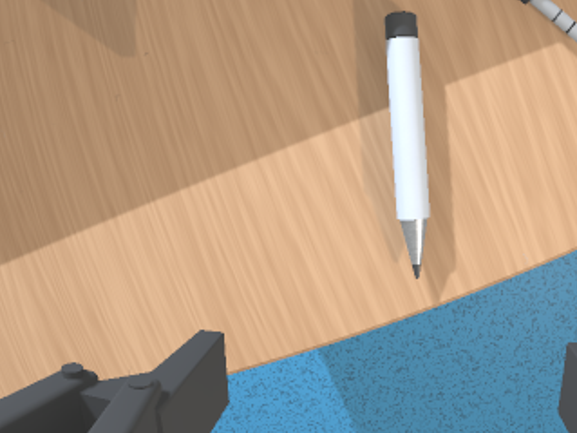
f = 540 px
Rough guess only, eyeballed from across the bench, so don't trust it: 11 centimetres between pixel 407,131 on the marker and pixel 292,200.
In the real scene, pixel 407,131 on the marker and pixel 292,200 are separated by 6 centimetres, point to point.
